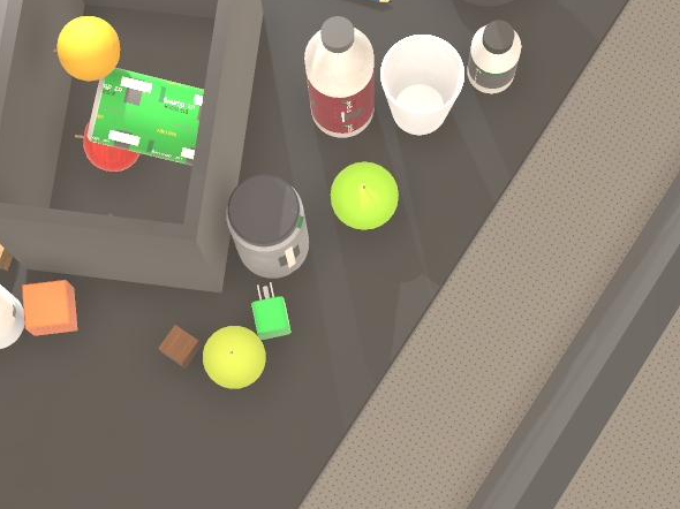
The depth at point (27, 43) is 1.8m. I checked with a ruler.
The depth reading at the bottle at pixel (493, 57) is 1.92m.
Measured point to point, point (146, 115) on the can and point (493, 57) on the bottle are 0.45m apart.
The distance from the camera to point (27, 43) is 1.8m.
